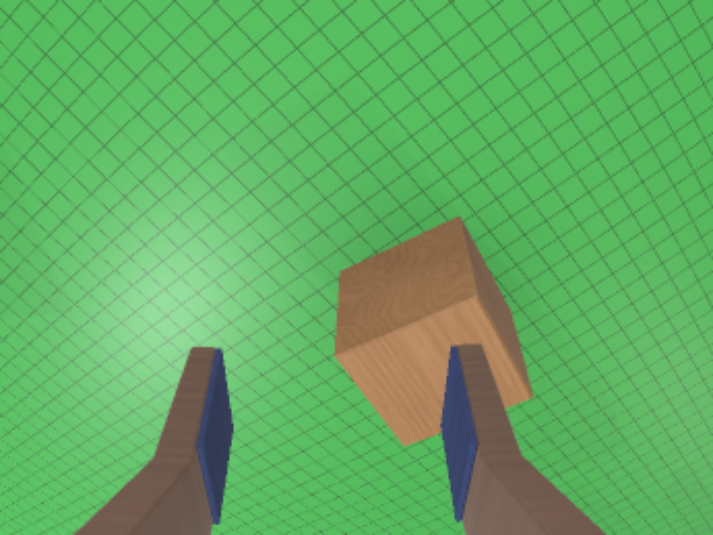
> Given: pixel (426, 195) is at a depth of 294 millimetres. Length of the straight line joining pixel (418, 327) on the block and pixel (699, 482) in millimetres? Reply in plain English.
Pixel (418, 327) on the block and pixel (699, 482) are 288 millimetres apart.
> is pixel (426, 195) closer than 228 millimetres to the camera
No.
